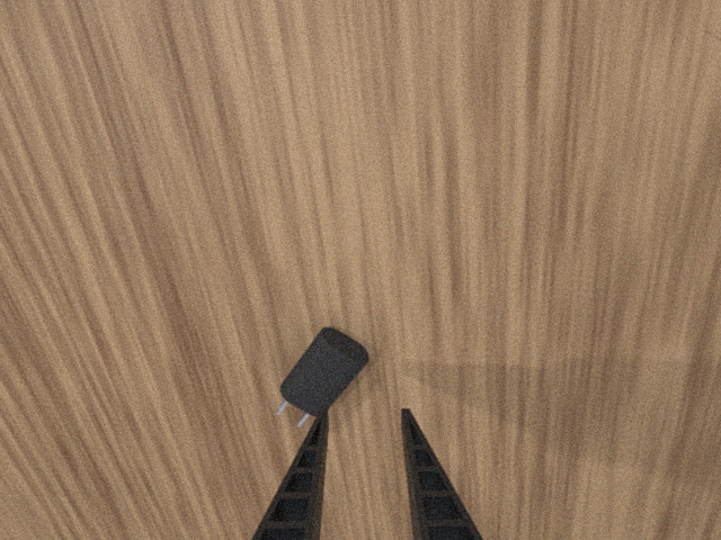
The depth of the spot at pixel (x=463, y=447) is 24.6 centimeters.
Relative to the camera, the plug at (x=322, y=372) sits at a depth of 21.4 centimeters.
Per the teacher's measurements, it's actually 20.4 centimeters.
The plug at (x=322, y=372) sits 20.4 centimeters from the camera.
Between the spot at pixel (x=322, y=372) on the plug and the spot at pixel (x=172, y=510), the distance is 16.6 centimeters.
